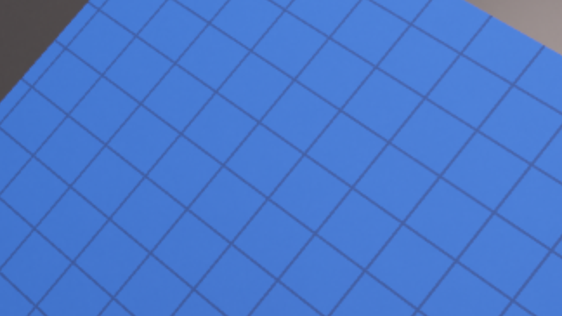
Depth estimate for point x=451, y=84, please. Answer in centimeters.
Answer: It's 32.5 centimeters away.
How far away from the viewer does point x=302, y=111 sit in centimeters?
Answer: 32.5 centimeters.
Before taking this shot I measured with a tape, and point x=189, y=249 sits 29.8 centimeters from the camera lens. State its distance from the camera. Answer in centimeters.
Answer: That's 29.8 centimeters.
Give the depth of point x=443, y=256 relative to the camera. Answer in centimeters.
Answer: The camera is 29.2 centimeters from point x=443, y=256.
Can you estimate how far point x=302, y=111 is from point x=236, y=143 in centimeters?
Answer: Straight line: 3.2 centimeters.
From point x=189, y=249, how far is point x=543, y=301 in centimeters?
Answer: I get 14.2 centimeters.
